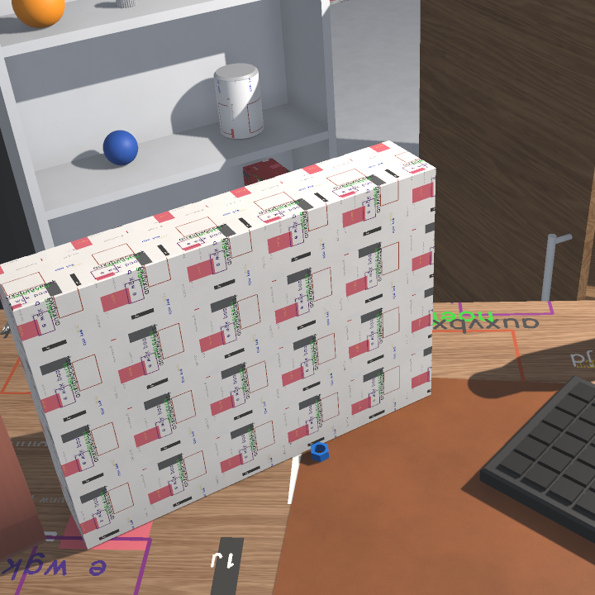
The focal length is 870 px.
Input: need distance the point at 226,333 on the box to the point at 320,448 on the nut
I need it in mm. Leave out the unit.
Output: 141
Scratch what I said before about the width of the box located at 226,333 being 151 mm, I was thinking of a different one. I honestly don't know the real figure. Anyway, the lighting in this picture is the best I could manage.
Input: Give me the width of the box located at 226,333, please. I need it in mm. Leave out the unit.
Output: 287
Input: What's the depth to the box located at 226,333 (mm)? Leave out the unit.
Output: 559
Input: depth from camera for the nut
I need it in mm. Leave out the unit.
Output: 648
